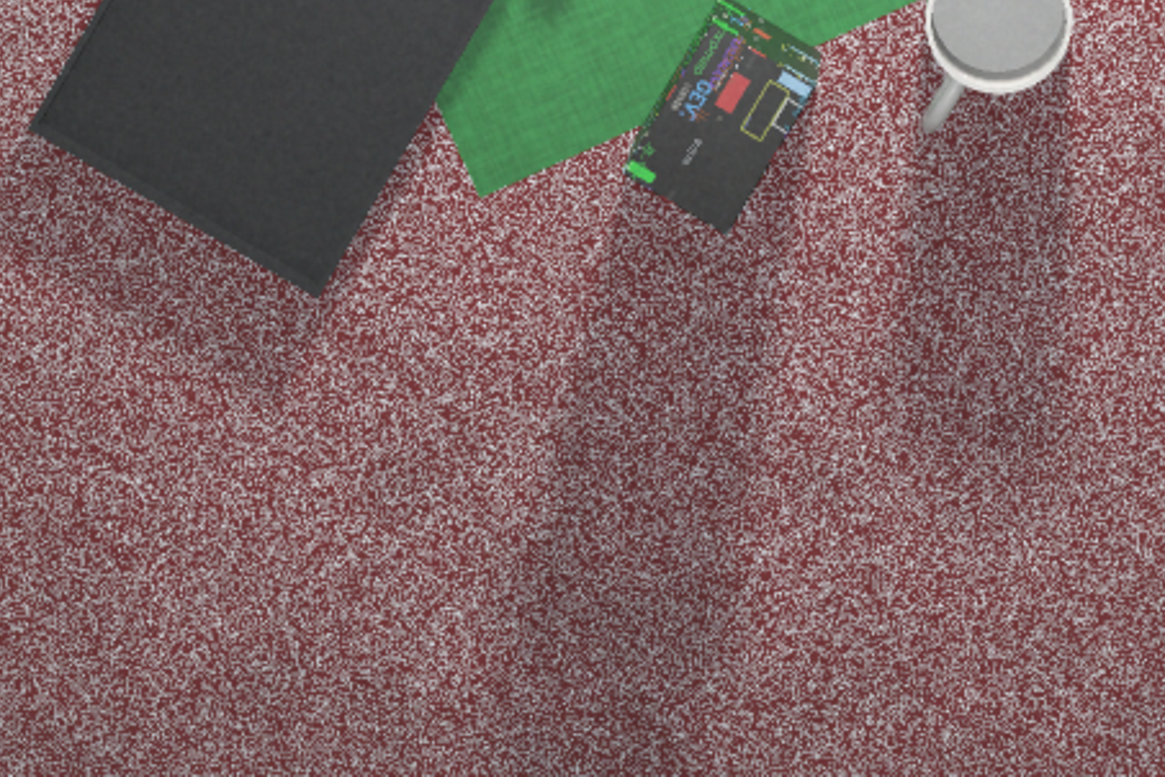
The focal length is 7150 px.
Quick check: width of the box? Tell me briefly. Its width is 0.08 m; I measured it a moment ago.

Using the given value, 0.08 m.

